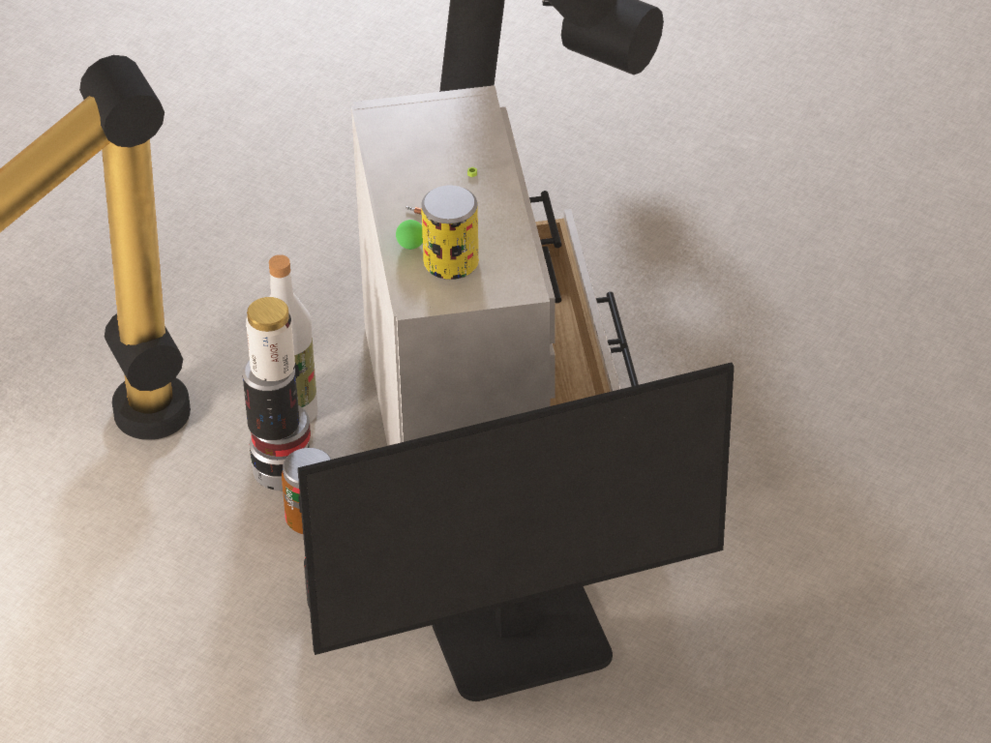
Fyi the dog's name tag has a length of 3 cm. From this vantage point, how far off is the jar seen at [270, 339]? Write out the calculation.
Real span ≈ 12.1 cm
Opposite edges: (266, 297), (274, 380)
Span in pixels = √((274 − 266)² + (380 − 297)²) = 83 px
Focal length ≈ 3080 px
Depth = focal length × real span / span in pixels = 3080 × 12.1 / 83 = 449.0 cm
